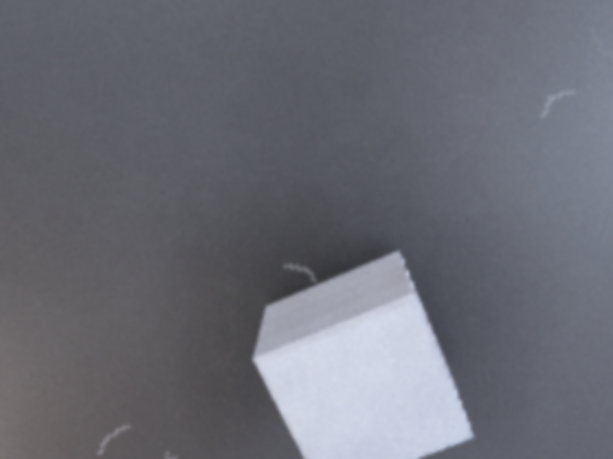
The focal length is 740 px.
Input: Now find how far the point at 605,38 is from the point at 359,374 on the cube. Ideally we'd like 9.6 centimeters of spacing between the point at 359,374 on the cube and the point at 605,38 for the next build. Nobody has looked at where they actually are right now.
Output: 6.9 centimeters.
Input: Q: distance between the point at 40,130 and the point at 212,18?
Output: 3.6 centimeters.
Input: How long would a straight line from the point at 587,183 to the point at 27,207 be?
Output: 10 centimeters.
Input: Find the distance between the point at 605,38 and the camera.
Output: 12.6 centimeters.
